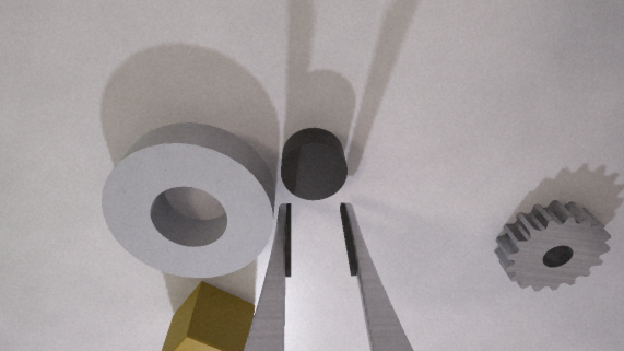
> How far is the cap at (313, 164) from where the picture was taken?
In camera coordinates, the cap at (313, 164) has a depth of 6 in.
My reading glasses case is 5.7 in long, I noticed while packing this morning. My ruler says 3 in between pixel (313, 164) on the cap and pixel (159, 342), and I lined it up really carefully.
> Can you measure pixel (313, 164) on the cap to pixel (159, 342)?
Pixel (313, 164) on the cap and pixel (159, 342) are 3 in apart.
